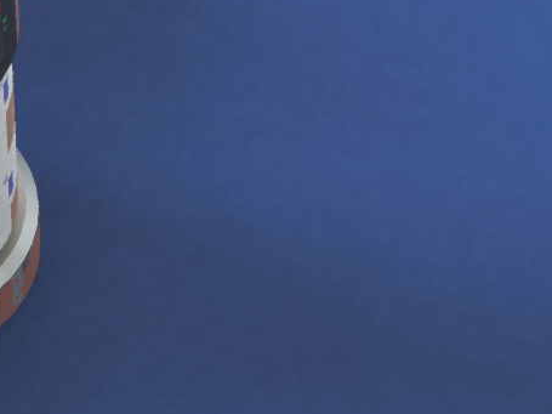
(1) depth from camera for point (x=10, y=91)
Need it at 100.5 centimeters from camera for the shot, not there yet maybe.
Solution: Seen from the camera, point (x=10, y=91) lies at a depth of 112.7 centimeters.
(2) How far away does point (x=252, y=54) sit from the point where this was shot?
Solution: The distance from the camera to point (x=252, y=54) is 127.9 centimeters.
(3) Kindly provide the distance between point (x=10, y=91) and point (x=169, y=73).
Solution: Measured point to point, point (x=10, y=91) and point (x=169, y=73) are 15.4 centimeters apart.
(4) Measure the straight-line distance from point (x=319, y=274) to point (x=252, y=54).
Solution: A string stretched from point (x=319, y=274) to point (x=252, y=54) would measure 9.3 centimeters.
